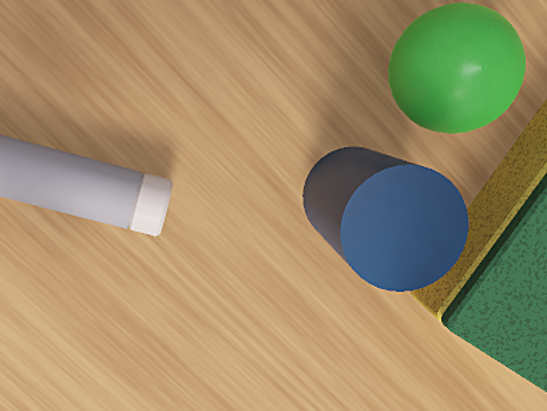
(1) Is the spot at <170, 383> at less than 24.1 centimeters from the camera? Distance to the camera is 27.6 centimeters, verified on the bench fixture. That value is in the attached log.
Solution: Nope
